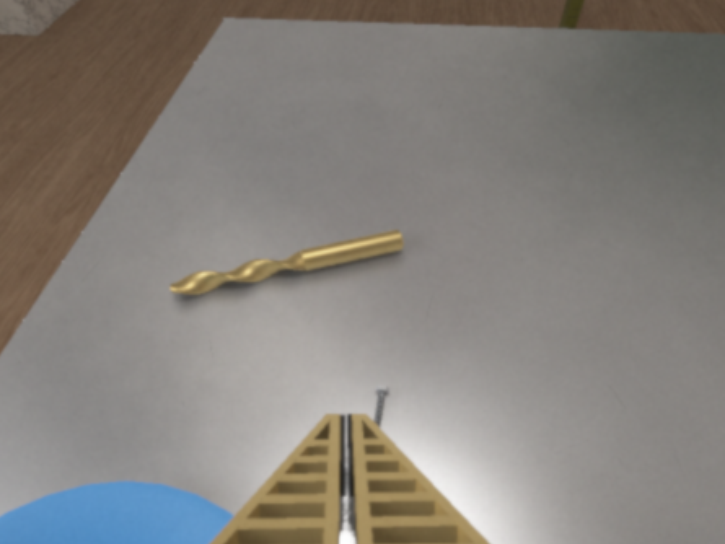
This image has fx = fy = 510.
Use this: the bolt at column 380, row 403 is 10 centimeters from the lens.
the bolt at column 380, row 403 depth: 10 centimeters.
